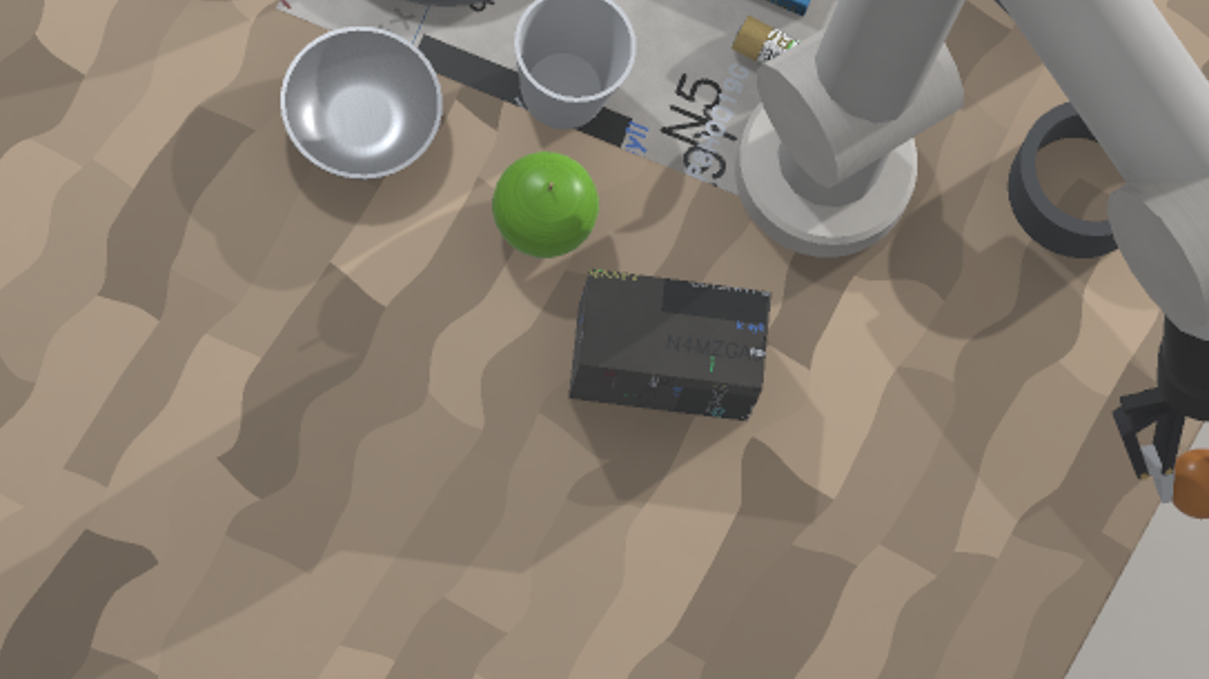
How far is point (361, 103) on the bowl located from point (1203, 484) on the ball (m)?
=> Going straight from point (361, 103) on the bowl to point (1203, 484) on the ball covers 0.66 m.
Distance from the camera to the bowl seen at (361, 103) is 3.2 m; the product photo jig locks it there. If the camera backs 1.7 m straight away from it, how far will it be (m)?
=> It works out to 4.9 m.
